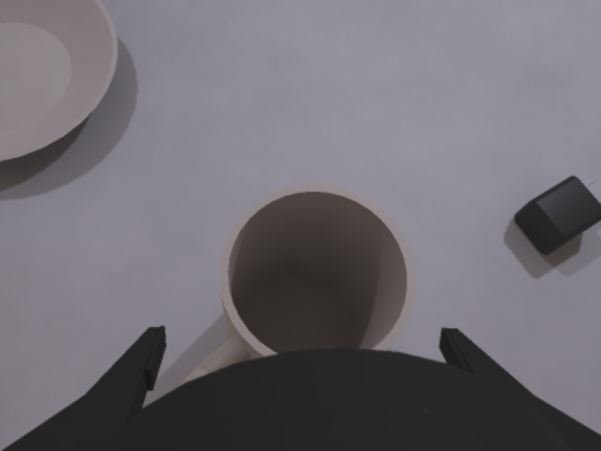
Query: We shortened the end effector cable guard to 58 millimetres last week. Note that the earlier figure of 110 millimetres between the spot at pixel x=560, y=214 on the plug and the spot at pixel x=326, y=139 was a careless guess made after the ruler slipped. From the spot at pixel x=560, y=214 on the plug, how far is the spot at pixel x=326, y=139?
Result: 138 millimetres.
